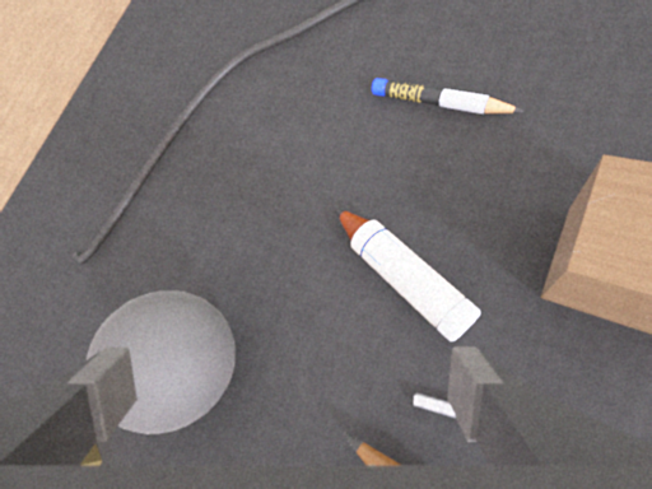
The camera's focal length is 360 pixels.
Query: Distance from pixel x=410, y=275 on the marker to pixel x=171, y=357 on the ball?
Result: 4.3 inches
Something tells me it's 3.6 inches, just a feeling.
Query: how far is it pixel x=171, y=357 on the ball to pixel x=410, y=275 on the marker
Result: 4.3 inches
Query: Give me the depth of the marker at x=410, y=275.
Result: 6.6 inches
